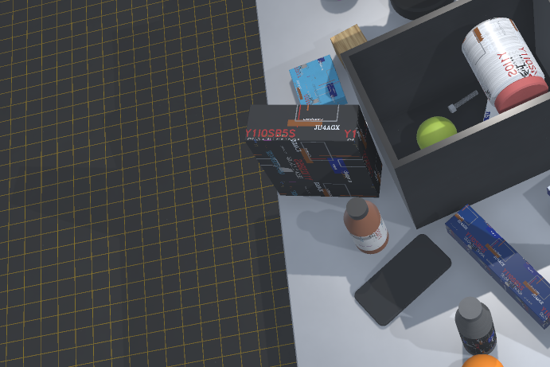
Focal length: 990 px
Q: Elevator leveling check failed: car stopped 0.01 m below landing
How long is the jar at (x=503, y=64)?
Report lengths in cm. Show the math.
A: Distance from the camera: about 135.2 cm
Edges: (481, 23), (524, 102)
Apparent span = sqrt((524 - 481)^2 + (102 - 23)^2) = 90 px
True span = distance from the camera * apparent span / focal length = 135.2 * 90 / 990 = 12.3 cm
